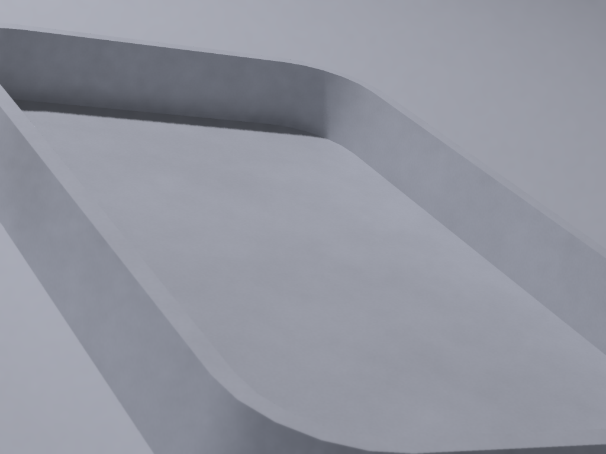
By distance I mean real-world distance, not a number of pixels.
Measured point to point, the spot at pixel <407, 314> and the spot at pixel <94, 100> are 18.3 cm apart.
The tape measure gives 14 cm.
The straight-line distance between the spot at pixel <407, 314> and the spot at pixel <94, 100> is 14 cm.
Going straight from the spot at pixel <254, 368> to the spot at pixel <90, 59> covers 16.3 cm.
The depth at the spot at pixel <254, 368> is 29.7 cm.
